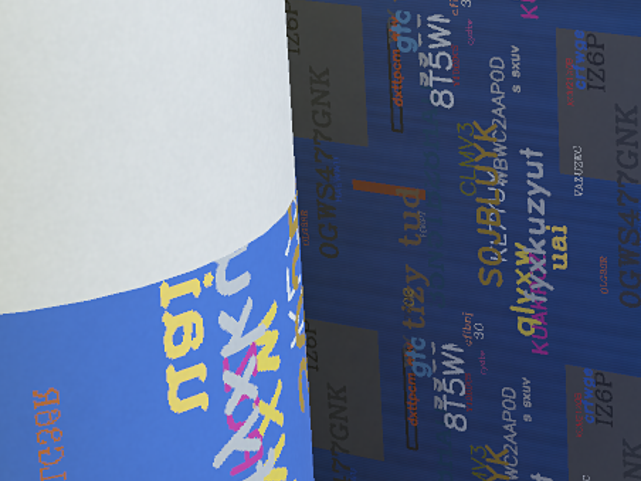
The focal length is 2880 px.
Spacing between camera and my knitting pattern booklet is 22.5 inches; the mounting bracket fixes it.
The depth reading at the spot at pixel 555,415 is 16.5 inches.
